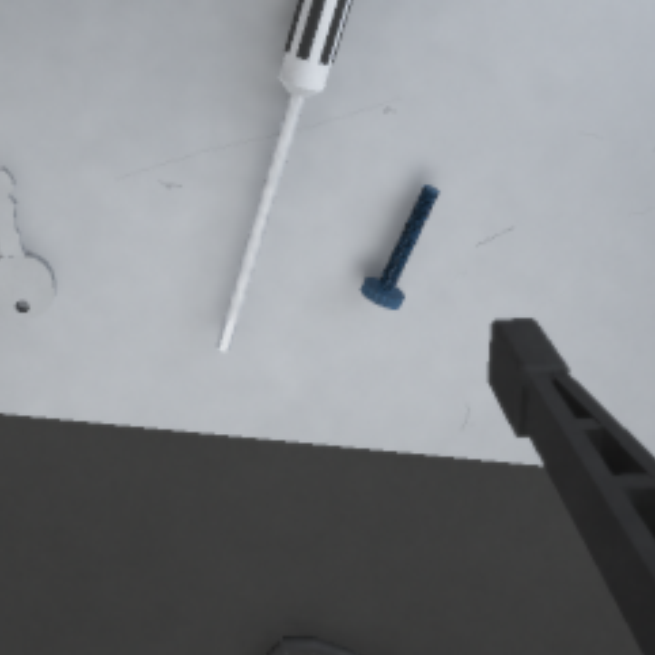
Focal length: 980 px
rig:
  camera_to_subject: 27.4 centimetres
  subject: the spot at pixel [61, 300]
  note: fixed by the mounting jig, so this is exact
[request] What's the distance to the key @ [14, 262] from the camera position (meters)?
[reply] 0.264 m
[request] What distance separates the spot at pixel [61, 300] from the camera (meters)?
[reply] 0.274 m
